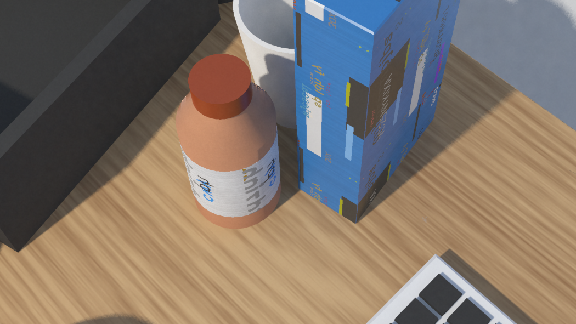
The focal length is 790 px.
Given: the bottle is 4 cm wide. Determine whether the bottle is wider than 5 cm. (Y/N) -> N
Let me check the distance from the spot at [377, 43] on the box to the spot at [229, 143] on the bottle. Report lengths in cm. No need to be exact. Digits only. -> 8
